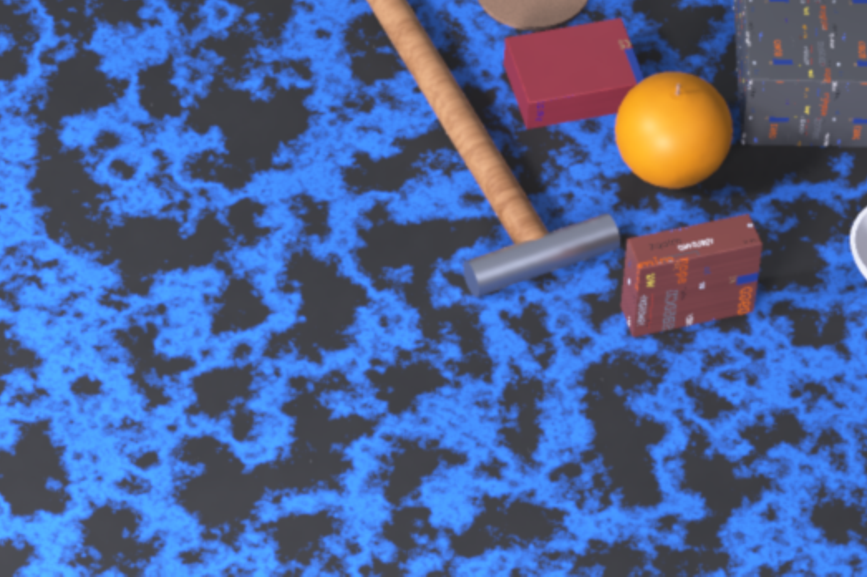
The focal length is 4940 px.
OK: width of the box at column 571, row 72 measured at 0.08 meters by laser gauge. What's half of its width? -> 0.04 meters
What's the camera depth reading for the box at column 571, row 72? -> 3.09 meters
